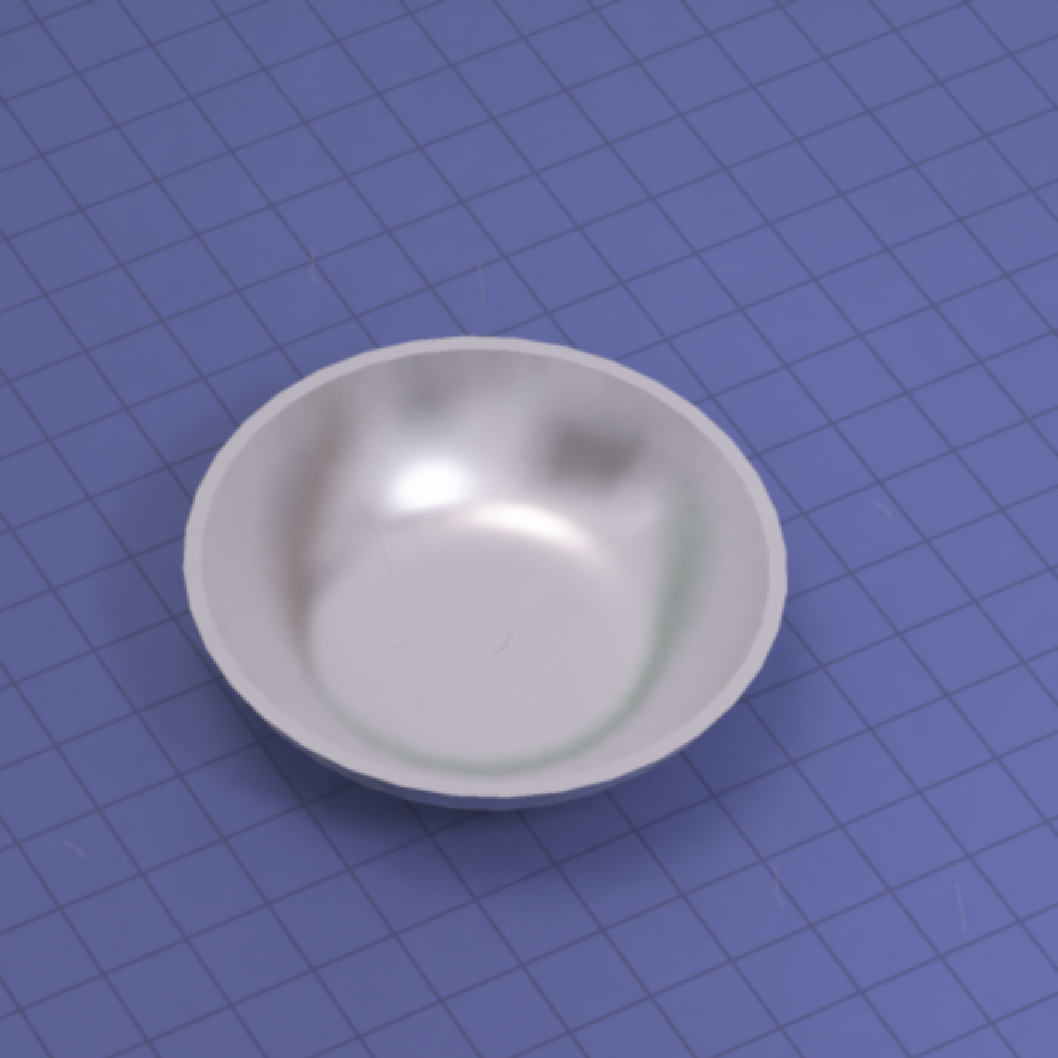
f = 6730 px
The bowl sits 1.2 m from the camera.
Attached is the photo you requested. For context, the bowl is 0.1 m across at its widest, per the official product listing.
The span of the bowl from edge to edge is 0.1 m.
